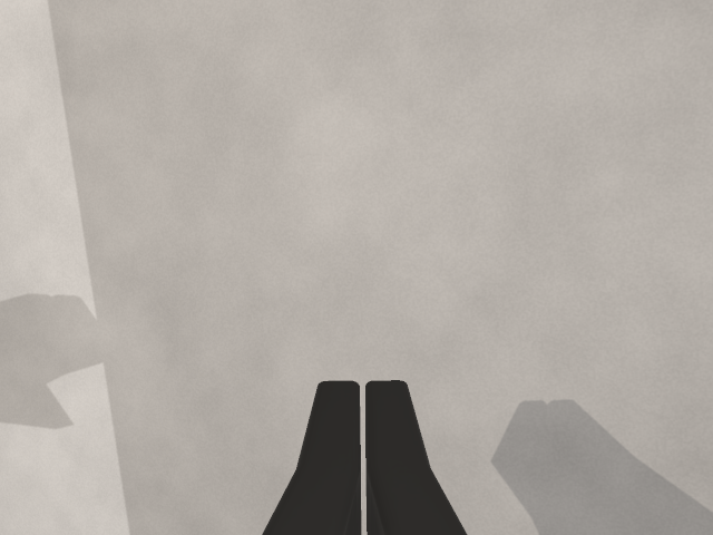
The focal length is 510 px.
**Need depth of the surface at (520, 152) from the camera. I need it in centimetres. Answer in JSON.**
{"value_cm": 13.8}

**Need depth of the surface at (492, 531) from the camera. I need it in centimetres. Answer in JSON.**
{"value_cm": 15.1}

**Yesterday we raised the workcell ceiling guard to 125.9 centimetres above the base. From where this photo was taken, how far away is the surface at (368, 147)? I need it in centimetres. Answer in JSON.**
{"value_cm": 15}

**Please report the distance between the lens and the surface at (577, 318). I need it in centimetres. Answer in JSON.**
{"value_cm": 13.8}

